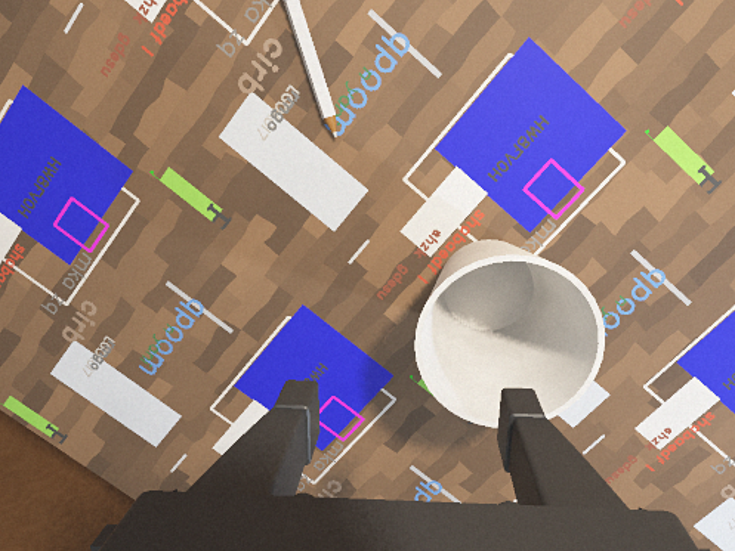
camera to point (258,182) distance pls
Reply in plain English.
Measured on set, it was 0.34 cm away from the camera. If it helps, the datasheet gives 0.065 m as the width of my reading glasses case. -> Roughly 0.336 m. The 0.34 cm figure must have the wrong number or unit.
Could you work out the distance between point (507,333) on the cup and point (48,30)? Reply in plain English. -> Somewhere around 0.334 m.
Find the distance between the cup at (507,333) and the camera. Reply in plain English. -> 0.333 m or so.
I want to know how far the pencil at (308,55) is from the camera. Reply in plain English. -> Looks like 0.303 m.
